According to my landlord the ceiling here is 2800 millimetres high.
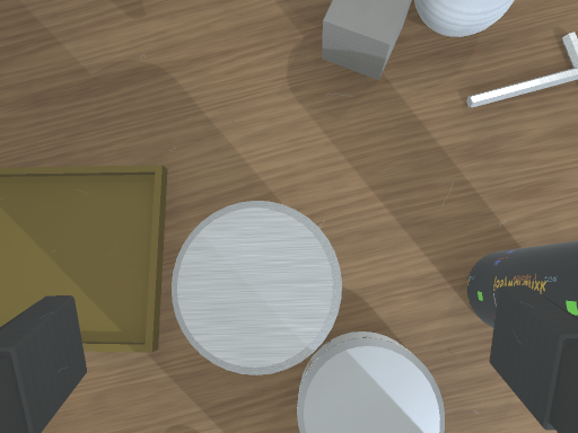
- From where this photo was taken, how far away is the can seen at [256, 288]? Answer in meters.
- 0.163 metres
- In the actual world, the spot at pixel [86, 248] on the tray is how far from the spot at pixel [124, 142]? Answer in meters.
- 0.084 metres
